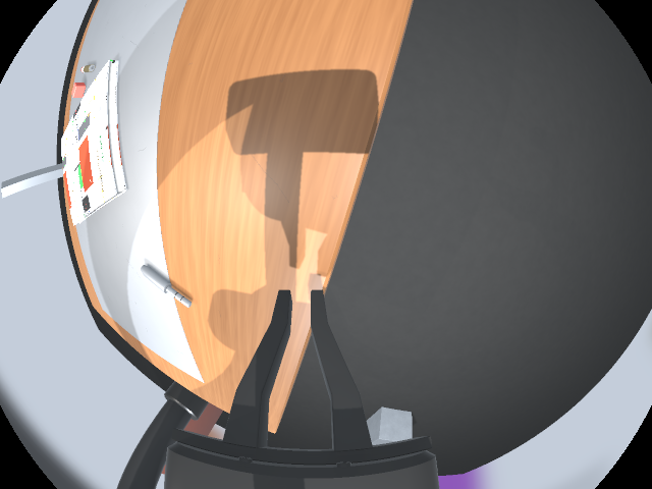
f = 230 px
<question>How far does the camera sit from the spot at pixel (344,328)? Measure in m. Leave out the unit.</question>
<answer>1.254</answer>
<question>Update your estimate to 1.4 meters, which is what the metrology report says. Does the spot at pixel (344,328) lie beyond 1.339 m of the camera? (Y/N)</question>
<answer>Y</answer>
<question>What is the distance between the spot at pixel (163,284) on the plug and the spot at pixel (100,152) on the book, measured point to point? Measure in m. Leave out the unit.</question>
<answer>0.172</answer>
